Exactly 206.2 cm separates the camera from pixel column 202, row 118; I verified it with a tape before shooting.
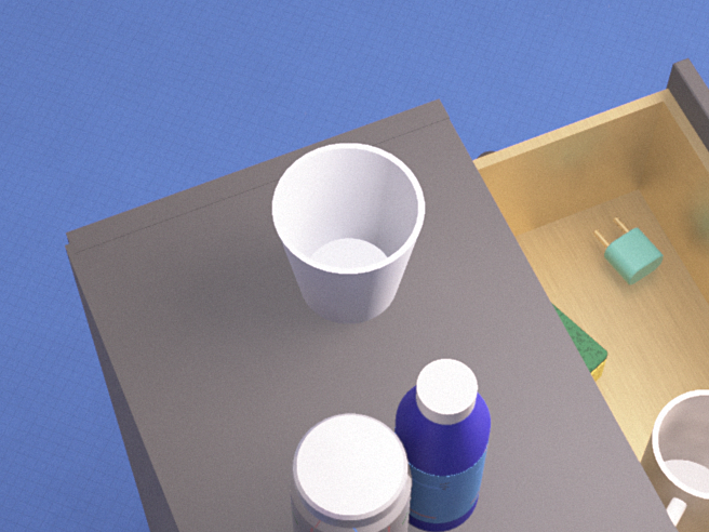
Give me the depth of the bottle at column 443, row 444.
103.8 cm
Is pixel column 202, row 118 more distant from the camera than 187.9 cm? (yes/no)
yes
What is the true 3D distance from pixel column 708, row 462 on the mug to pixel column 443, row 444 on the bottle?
41 cm
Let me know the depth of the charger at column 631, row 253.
145.6 cm
